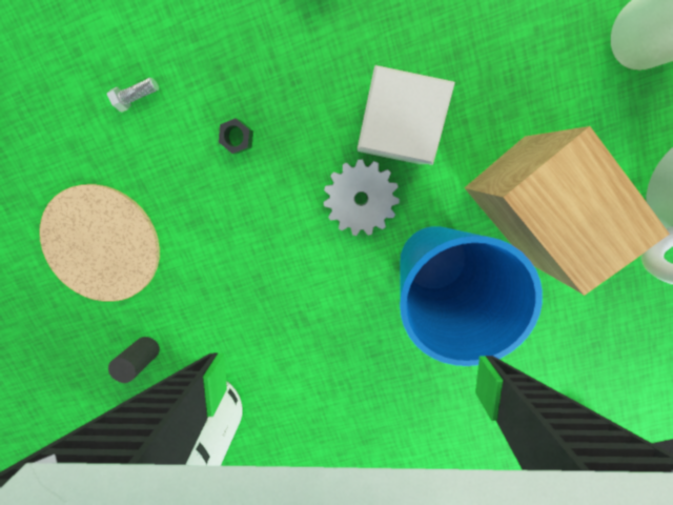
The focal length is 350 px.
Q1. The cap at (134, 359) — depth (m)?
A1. About 0.249 m

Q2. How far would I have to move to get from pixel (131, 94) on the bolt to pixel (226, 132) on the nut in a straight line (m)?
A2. About 0.062 m

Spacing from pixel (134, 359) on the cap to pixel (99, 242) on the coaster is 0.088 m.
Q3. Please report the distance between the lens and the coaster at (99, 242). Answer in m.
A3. About 0.255 m

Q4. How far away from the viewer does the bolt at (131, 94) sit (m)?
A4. About 0.223 m

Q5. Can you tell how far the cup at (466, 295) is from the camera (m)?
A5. About 0.227 m

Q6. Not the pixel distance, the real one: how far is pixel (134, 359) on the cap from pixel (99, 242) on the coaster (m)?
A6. 0.088 m

